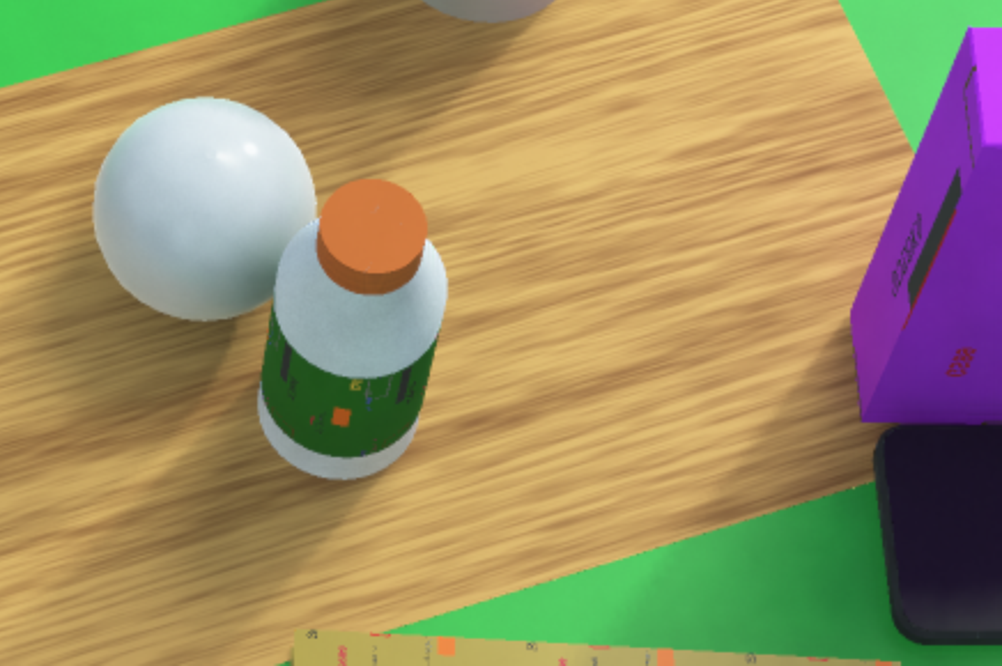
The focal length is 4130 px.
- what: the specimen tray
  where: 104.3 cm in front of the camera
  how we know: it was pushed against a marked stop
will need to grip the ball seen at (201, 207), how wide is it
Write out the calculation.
Distance from the camera ~ 121.4 cm
Edges: (105, 157), (284, 251)
Span in the image = sqrt((284 - 105)**2 + (251 - 157)**2) = 202 px
True span = distance from the camera * span in the image / focal length = 121.4 * 202 / 4130 = 5.9 cm
